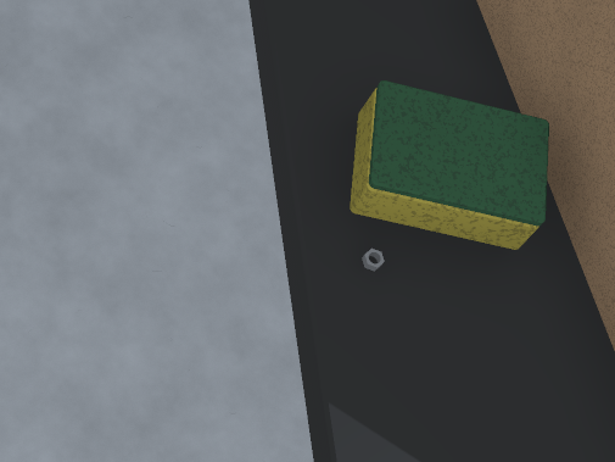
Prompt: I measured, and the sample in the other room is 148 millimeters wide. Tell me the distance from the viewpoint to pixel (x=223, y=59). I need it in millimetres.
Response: 2060 millimeters

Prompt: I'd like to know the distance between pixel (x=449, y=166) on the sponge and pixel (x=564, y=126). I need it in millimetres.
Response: 76 millimeters

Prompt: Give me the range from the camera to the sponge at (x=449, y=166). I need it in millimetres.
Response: 1043 millimeters

